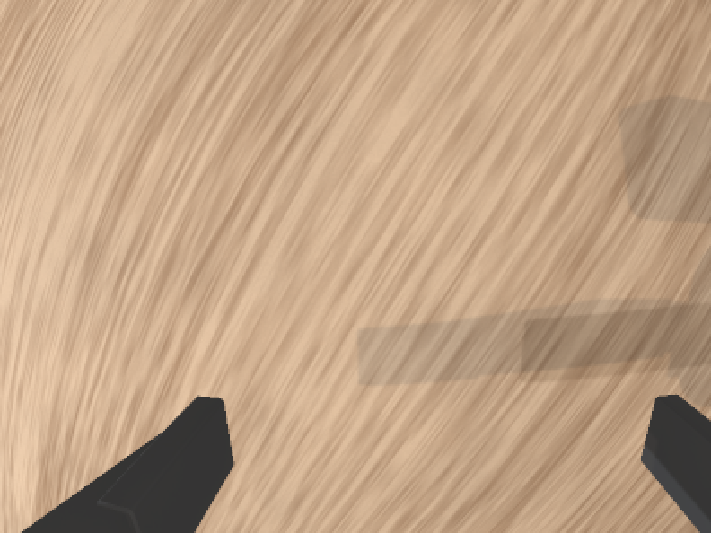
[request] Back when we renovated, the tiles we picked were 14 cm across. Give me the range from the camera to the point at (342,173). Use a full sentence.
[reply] The depth of the point at (342,173) is 12.6 cm.
